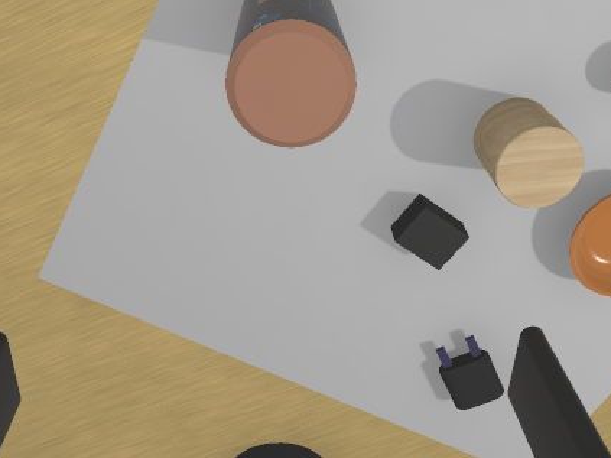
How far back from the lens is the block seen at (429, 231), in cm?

44.7 cm

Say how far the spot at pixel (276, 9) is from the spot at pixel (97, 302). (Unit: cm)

27.2 cm

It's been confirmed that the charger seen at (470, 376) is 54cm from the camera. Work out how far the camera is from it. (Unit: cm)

54 cm

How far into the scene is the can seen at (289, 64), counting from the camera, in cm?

29.9 cm

